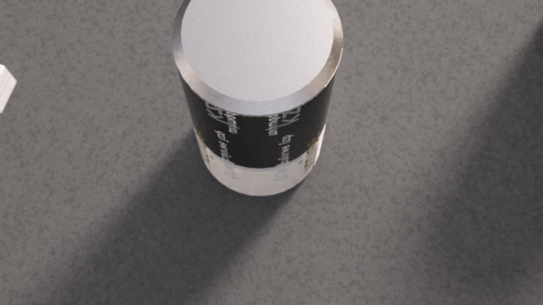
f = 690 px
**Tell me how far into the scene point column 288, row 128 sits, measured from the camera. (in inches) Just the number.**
10.7

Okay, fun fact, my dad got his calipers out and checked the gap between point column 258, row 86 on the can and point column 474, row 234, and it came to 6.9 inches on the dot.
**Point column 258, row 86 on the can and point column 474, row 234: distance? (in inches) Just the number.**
6.9

